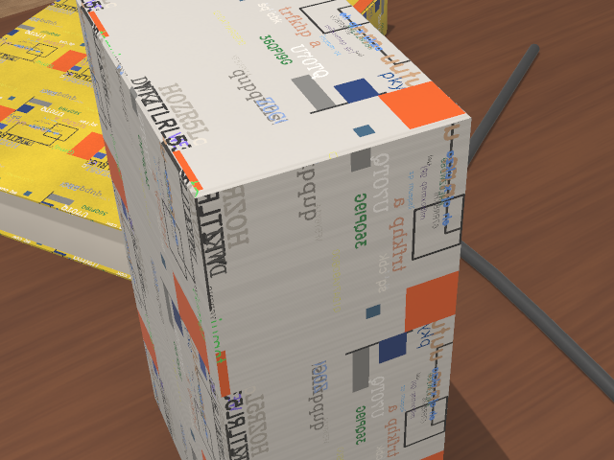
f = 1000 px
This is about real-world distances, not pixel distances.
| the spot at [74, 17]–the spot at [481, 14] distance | 9 inches |
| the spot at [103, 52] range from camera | 10 inches |
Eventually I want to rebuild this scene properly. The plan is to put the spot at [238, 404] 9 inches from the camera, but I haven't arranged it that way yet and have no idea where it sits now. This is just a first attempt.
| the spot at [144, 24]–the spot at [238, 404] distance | 4 inches |
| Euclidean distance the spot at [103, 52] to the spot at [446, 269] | 4 inches |
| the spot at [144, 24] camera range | 10 inches |
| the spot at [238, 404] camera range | 10 inches |
